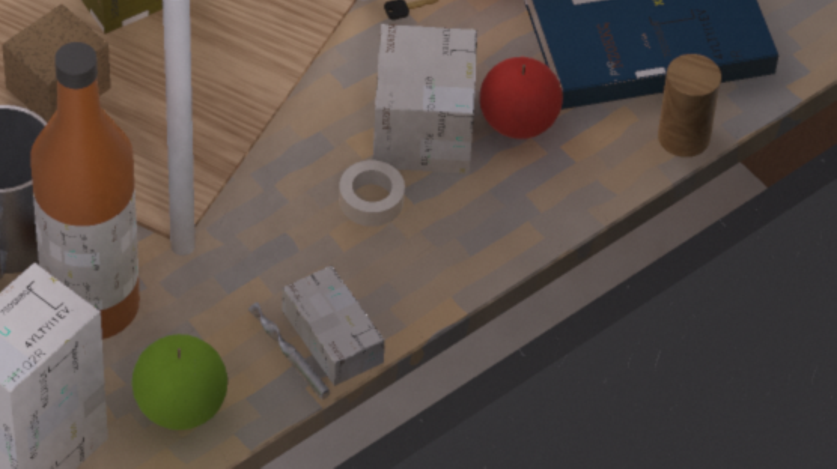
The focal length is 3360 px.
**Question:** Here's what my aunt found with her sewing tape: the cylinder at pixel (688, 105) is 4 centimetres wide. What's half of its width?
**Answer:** 2 centimetres

